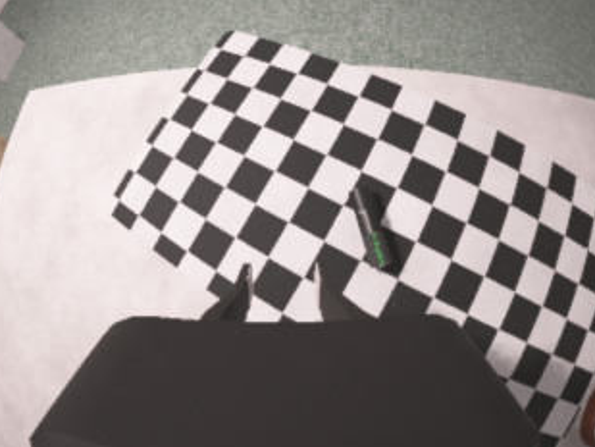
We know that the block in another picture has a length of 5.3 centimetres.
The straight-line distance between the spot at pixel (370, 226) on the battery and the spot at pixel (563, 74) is 161.4 centimetres.
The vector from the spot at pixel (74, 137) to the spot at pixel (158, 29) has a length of 154.4 centimetres.
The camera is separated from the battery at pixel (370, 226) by 24.9 centimetres.
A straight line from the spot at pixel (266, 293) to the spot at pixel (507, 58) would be 151.8 centimetres long.
